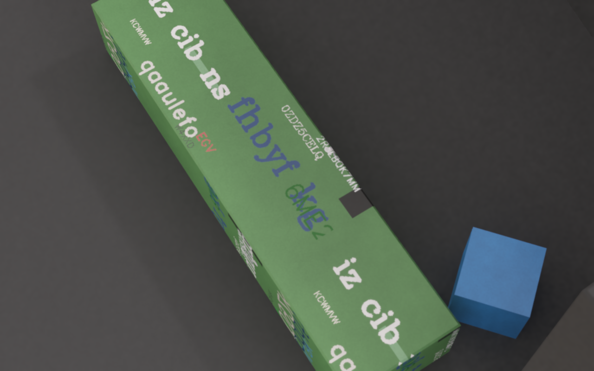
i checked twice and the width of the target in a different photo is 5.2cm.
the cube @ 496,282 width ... 3cm
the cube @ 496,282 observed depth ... 38.8cm
